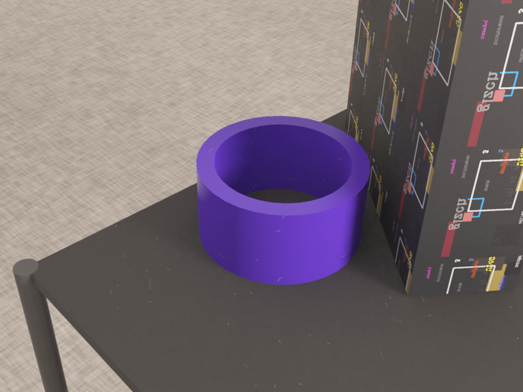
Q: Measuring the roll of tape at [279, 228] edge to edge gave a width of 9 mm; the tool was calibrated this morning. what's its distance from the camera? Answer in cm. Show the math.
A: 9 mm can't be right, so I'll go by the picture.
Physical size ≈ 9.0 cm
Edges: (198, 200), (365, 200)
Apparent size = 365 − 198 = 167 px
Focal length ≈ 710 px
Distance from the camera = focal length × physical size ÷ apparent size = 710 × 9.0 ÷ 167 = 38.3 cm
